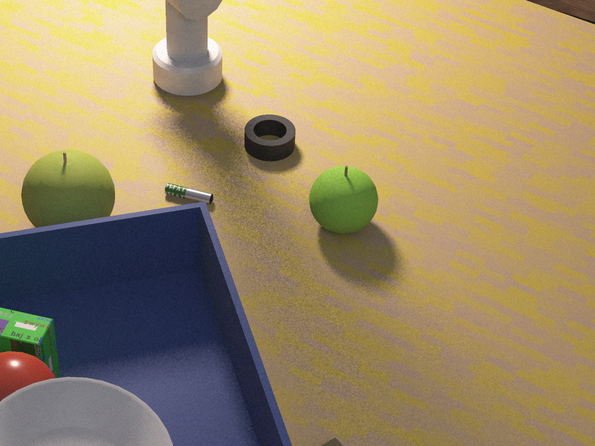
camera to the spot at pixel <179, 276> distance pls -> around 1121 millimeters
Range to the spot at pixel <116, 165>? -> around 1233 millimeters
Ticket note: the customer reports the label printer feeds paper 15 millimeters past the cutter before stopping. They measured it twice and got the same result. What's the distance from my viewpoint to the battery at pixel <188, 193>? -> around 1194 millimeters
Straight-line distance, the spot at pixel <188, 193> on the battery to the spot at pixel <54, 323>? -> around 191 millimeters
